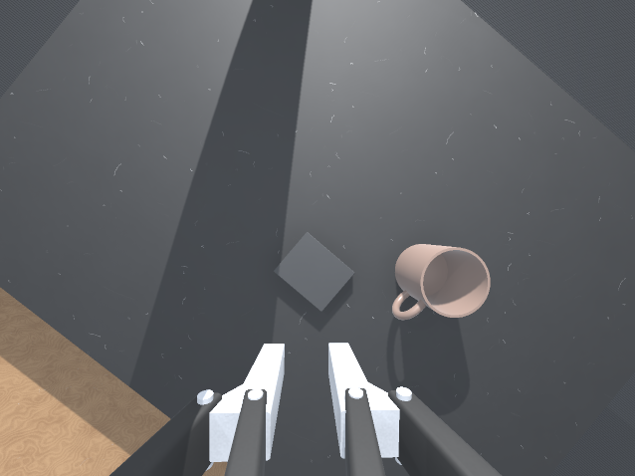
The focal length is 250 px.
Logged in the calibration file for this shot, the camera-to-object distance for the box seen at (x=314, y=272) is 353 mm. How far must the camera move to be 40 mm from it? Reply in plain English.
Going by the figure you gave, it's 313 mm.
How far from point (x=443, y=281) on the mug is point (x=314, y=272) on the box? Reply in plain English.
Taking depth into account, point (x=314, y=272) on the box and point (x=443, y=281) on the mug are 196 mm apart.
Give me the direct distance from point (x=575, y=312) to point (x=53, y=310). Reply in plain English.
Between point (x=575, y=312) and point (x=53, y=310), the distance is 787 mm.
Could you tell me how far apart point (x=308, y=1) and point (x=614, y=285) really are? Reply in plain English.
The vector from point (x=308, y=1) to point (x=614, y=285) has a length of 632 mm.
